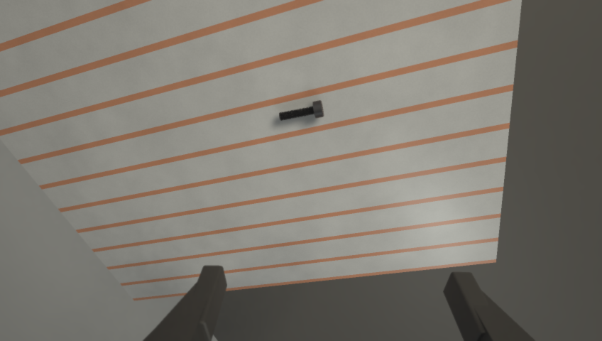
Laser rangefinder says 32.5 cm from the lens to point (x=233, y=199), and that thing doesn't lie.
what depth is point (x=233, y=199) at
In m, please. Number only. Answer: 0.325
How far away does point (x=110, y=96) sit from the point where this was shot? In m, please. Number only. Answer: 0.275
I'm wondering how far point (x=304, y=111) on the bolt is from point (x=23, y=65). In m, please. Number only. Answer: 0.263
